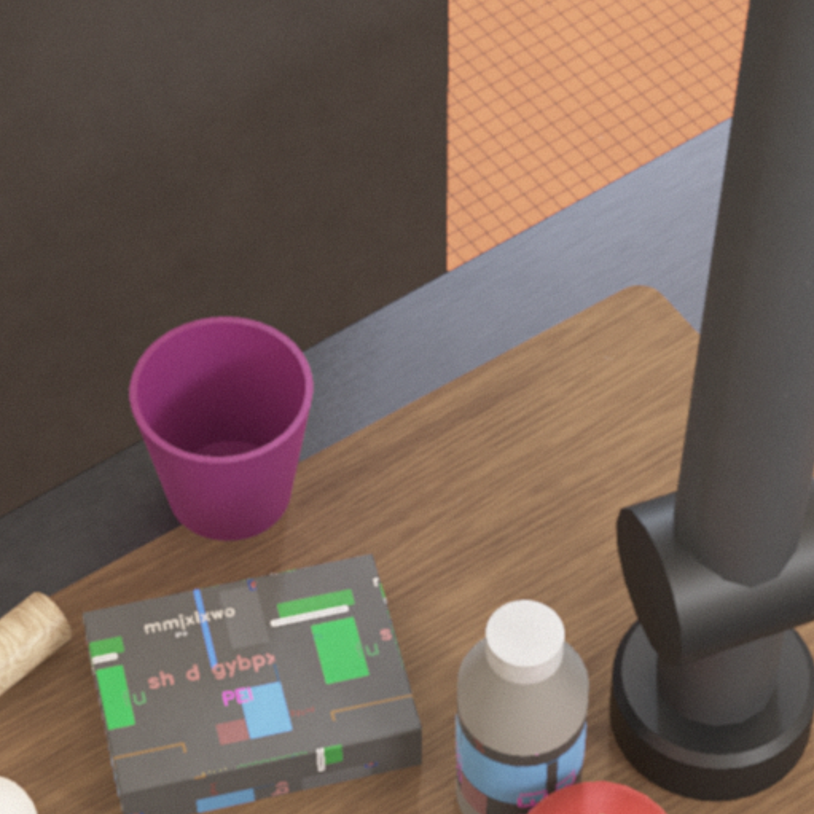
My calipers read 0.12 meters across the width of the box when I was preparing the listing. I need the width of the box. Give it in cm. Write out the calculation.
Real span ≈ 12.0 cm (as stated)
No estimate is needed, so the answer is 12.0 cm.
